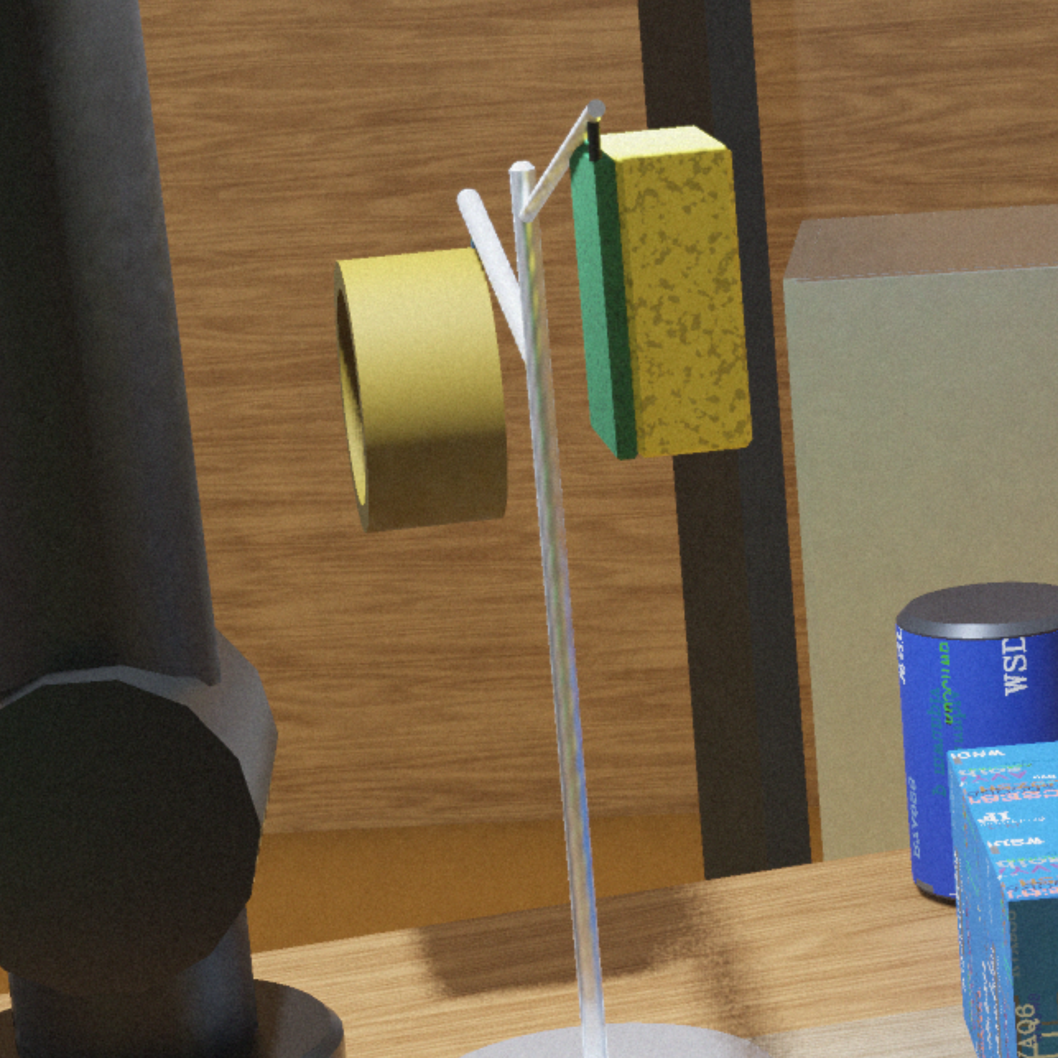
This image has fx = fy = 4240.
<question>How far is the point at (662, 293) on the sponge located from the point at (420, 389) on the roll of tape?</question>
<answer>Approx. 26.9 centimetres.</answer>
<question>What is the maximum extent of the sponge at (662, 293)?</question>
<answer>Approx. 9.2 centimetres.</answer>
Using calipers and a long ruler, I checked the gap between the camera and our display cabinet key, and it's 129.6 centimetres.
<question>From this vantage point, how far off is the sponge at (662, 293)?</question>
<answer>Approx. 117.6 centimetres.</answer>
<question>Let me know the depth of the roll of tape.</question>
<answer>Approx. 143.2 centimetres.</answer>
